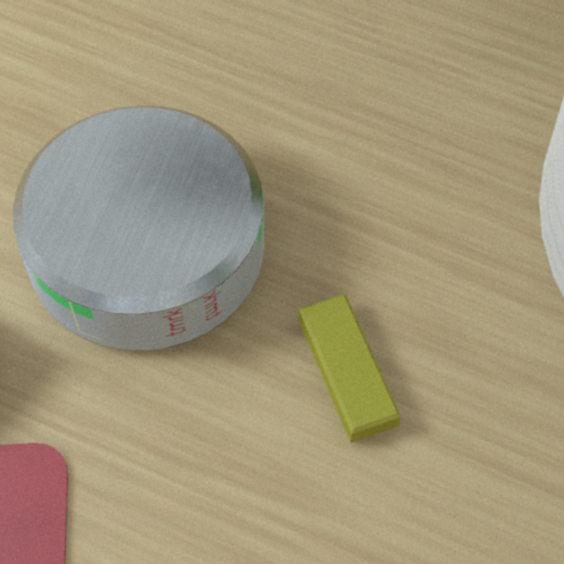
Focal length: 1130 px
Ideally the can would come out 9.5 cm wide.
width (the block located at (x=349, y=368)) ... 1.8 cm
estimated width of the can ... 8.3 cm
